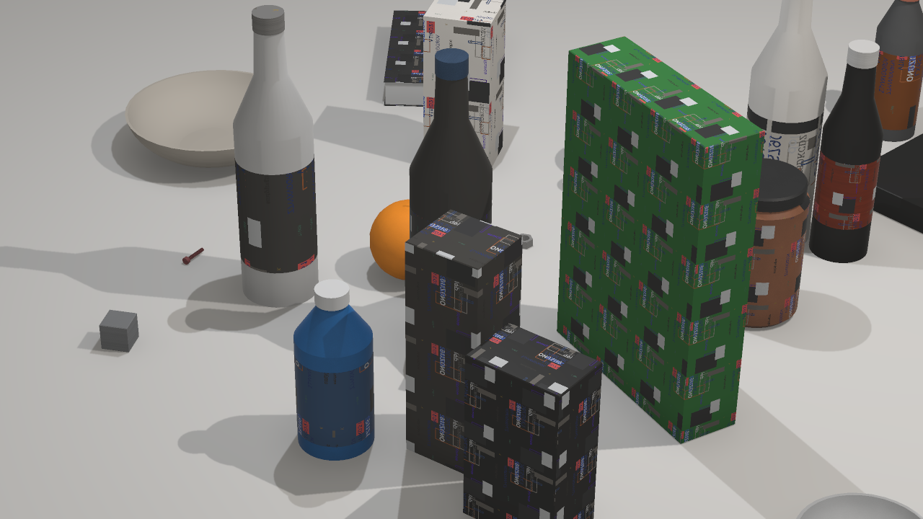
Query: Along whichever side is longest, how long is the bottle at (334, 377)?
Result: 0.17 metres.
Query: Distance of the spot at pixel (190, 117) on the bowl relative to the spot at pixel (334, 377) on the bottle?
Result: 0.66 metres.
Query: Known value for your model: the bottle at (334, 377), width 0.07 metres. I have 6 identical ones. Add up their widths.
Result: 0.42 metres.
